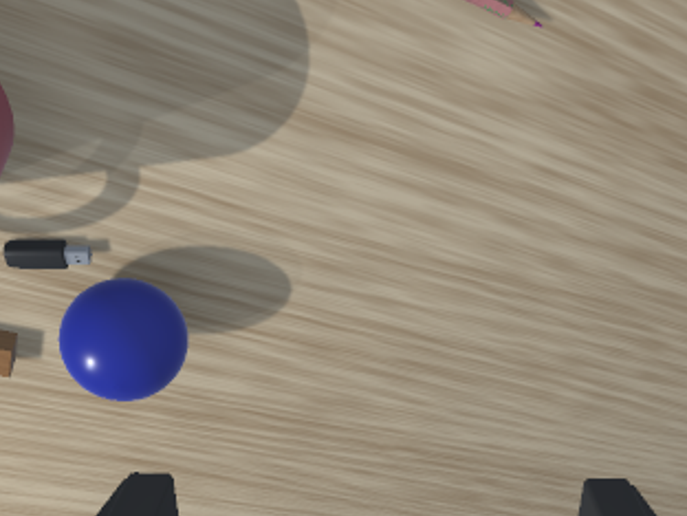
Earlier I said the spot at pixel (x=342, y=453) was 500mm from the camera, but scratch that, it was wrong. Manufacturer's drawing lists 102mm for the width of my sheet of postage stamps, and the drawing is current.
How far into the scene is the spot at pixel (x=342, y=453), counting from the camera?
533mm

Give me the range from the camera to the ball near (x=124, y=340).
360mm

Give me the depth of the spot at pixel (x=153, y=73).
334mm

